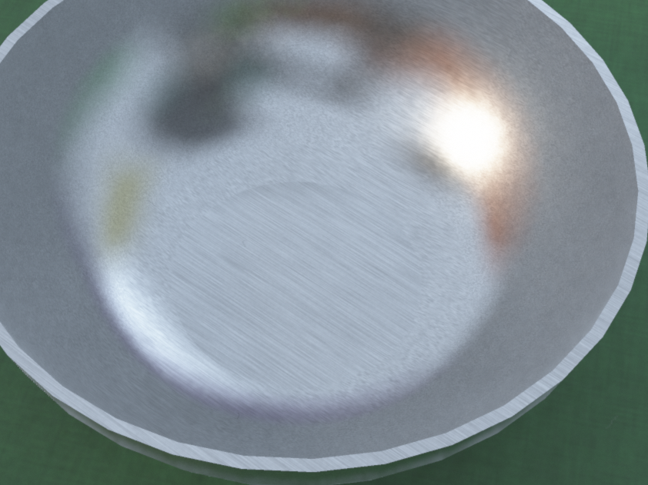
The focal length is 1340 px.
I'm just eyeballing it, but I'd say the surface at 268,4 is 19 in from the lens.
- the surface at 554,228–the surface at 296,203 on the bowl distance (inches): 3
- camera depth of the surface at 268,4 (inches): 15.3
